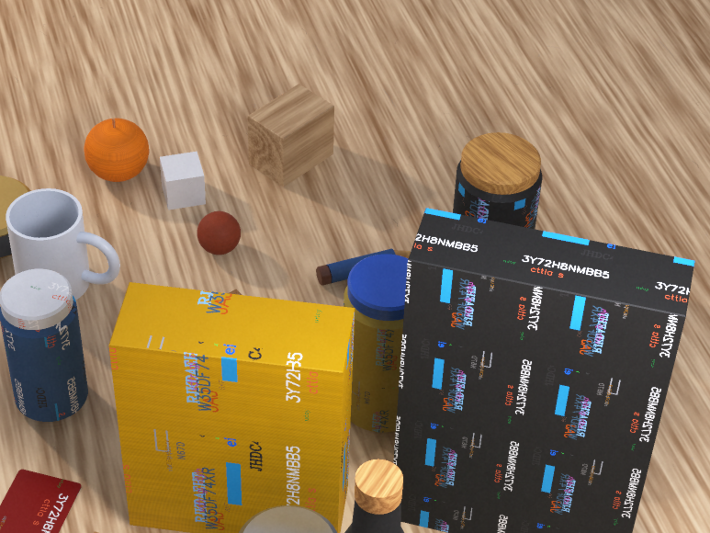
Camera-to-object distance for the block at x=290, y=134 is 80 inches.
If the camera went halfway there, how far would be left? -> That comes to 40 inches.
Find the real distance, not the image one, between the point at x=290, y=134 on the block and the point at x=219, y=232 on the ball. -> I get 6.7 inches.
